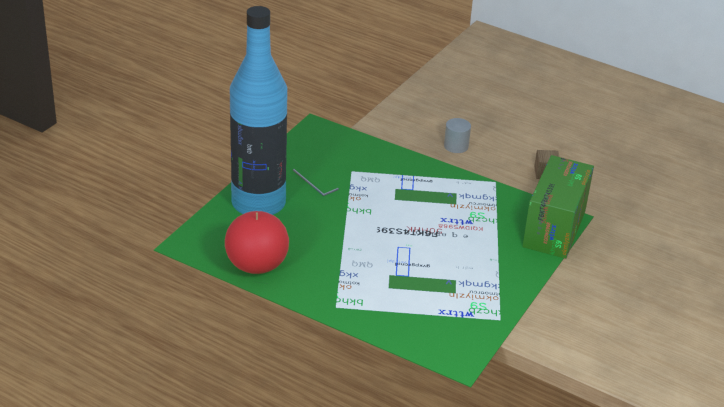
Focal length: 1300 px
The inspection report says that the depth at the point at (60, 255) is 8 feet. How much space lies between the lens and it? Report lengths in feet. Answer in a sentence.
No need to estimate: it's 8 feet.
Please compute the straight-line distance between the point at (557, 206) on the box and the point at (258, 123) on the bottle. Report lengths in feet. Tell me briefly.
Straight line: 1.2 feet.
